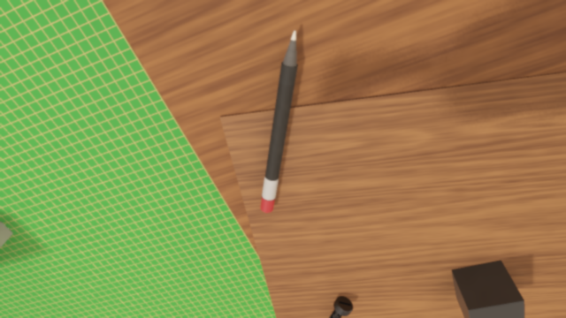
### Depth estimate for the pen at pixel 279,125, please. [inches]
8.4 in

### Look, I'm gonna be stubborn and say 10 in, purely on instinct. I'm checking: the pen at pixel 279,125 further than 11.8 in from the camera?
no

